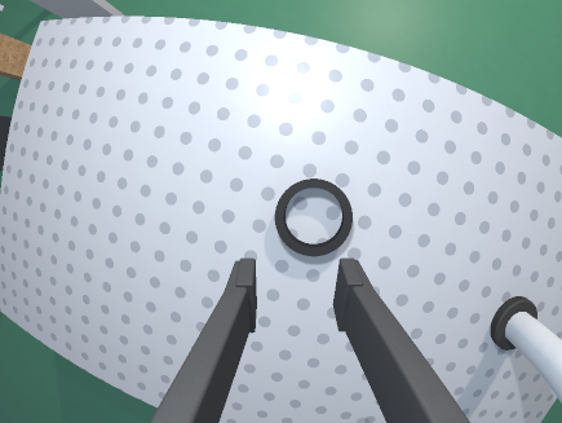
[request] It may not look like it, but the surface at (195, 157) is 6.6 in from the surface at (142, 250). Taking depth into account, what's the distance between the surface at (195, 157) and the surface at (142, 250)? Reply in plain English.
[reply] Straight-line distance, the surface at (195, 157) to the surface at (142, 250): 6.6 in.
